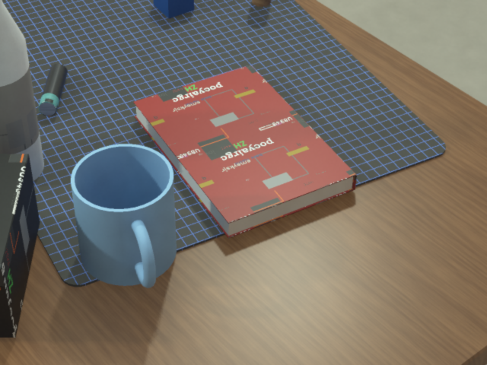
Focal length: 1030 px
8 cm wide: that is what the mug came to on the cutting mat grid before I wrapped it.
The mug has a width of 8 cm.
